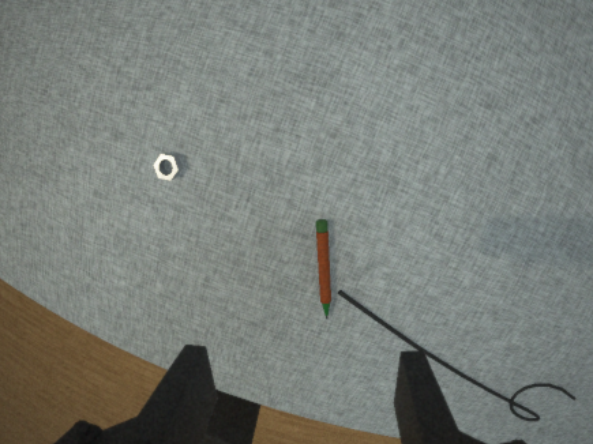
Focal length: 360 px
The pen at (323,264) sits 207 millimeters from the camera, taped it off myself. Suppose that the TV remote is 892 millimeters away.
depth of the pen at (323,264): 207 millimeters
